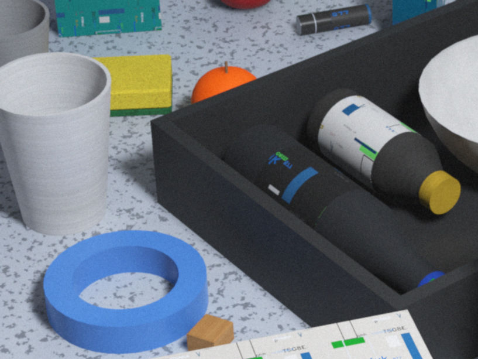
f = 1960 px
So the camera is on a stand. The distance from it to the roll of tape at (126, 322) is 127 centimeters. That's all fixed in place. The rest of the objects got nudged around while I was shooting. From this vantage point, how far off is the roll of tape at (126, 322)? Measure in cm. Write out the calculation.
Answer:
Depth ≈ 127.0 cm (your figure)
So the depth is 127.0 cm.
